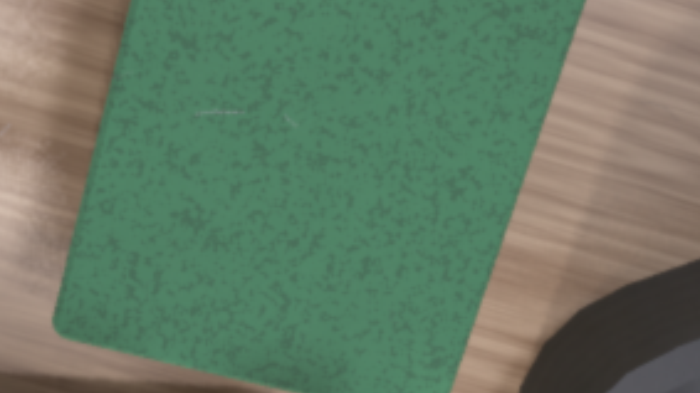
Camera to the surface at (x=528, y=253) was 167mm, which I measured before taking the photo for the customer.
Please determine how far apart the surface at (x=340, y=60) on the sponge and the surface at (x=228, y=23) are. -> Around 12mm.
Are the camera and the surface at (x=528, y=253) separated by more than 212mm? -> No.
